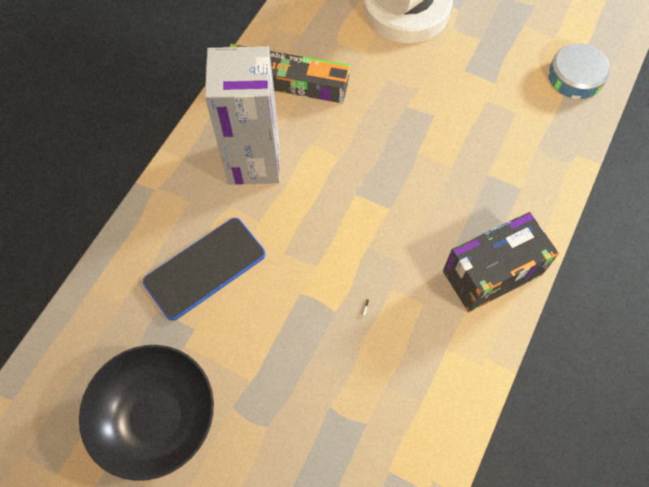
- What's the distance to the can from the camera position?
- 101.7 cm
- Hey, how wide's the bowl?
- 15.3 cm
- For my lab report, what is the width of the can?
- 8.3 cm
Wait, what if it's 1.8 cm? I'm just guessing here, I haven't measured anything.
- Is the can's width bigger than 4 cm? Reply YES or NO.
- YES
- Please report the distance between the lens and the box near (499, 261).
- 84.7 cm
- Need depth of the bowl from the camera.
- 84.3 cm
